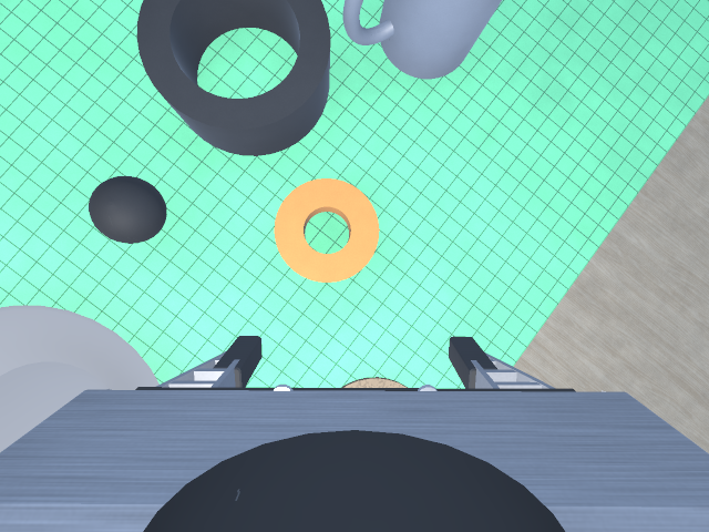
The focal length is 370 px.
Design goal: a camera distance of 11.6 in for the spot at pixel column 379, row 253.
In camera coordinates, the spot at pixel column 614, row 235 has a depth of 43.6 in.
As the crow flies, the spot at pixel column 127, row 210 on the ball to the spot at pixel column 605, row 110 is 13.7 in.
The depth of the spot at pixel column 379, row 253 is 10.8 in.
